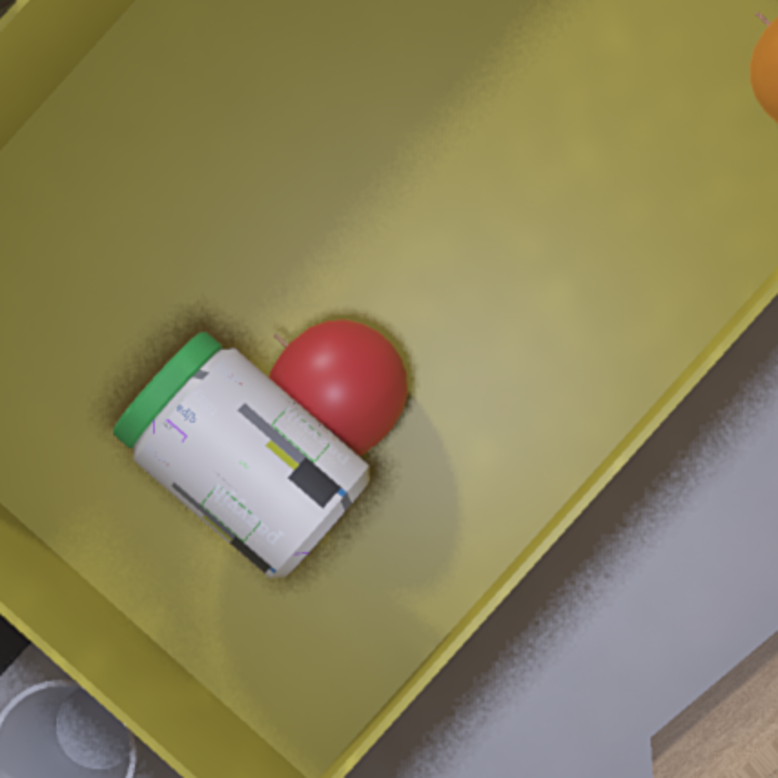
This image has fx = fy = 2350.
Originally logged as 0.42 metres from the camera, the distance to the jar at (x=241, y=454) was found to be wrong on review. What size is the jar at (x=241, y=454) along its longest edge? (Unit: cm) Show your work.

Depth ≈ 125.6 cm
Edge pixels: (153, 378), (328, 529)
Size in the image = sqrt((328 - 153)^2 + (529 - 378)^2) = 231 px
Physical size = depth * size in the image / focal length = 125.6 * 231 / 2350 = 12.3 cm
